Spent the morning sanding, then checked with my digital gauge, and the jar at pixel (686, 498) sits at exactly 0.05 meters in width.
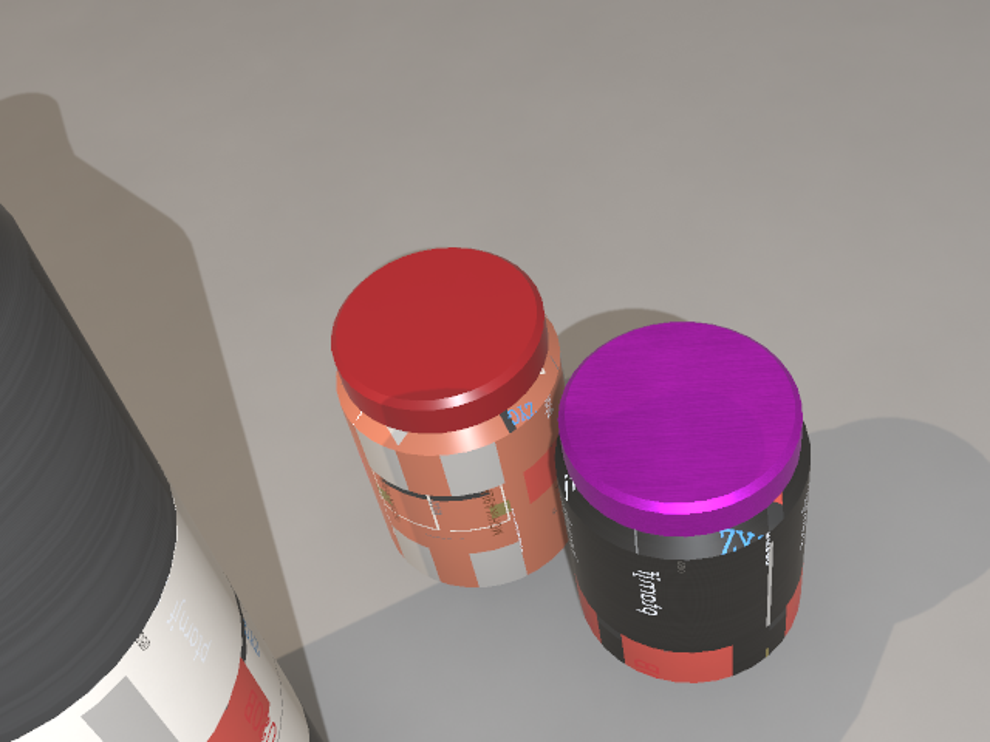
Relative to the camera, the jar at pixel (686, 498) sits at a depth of 0.25 meters.
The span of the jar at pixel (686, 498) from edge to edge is 0.05 meters.
